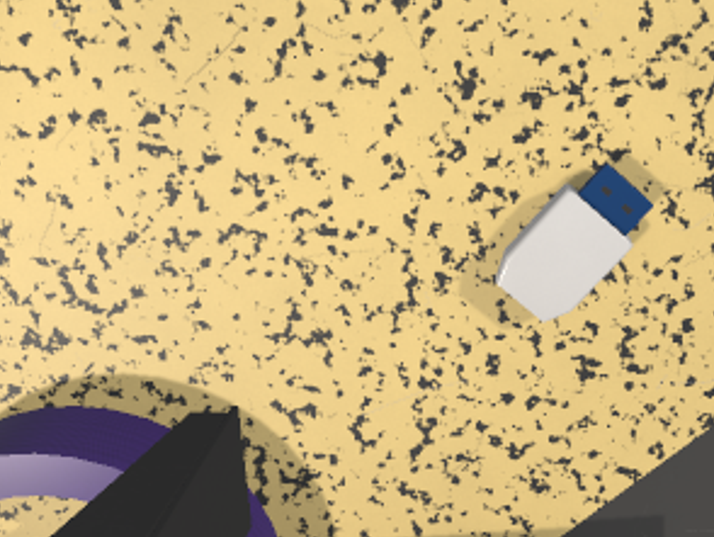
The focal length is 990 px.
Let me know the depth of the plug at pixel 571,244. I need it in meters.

Its depth is about 0.213 m.

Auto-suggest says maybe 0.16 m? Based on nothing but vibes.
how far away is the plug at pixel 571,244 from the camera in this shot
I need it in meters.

Roughly 0.213 m.

